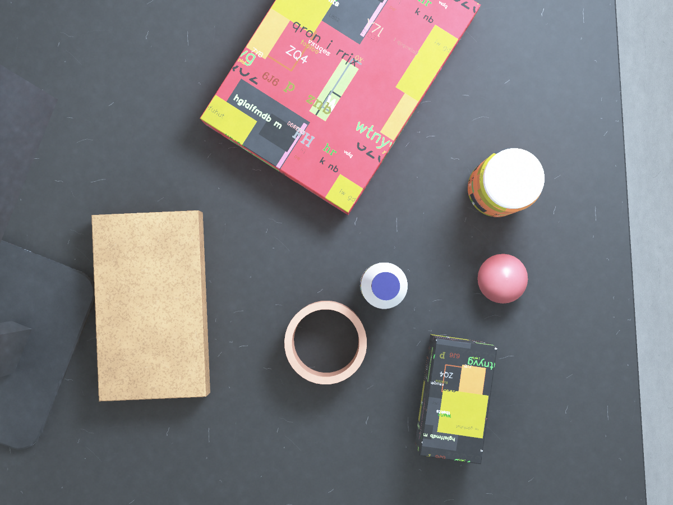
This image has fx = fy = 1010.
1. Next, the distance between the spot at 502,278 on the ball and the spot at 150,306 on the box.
39.8 cm
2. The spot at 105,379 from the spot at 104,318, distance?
6.9 cm
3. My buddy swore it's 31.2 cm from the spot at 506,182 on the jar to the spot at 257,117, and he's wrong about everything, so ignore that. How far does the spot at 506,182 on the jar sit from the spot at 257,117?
28.9 cm
